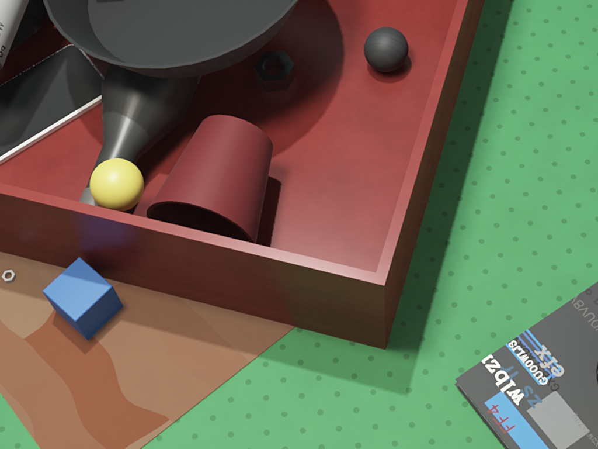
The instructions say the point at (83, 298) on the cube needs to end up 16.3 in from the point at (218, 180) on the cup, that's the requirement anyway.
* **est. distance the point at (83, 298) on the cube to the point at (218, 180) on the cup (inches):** 5.6
